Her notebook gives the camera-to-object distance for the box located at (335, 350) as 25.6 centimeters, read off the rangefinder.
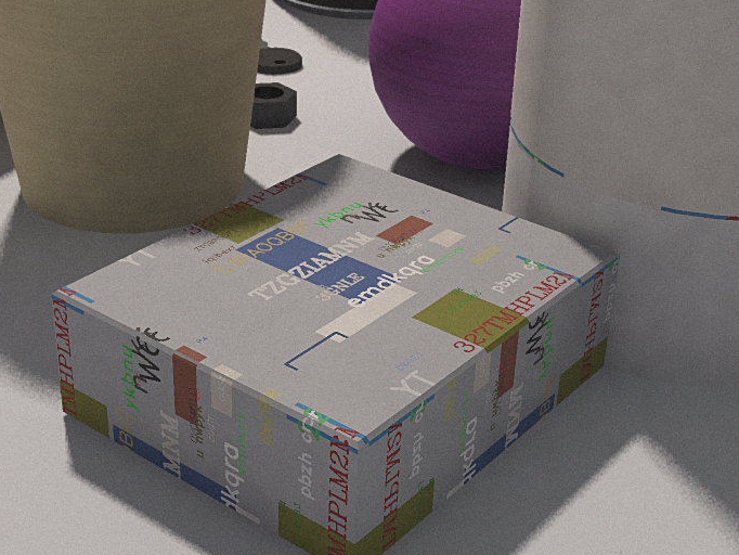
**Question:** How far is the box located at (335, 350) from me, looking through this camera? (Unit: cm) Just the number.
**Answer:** 25.6

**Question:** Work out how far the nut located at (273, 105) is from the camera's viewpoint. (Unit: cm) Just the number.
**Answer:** 42.7

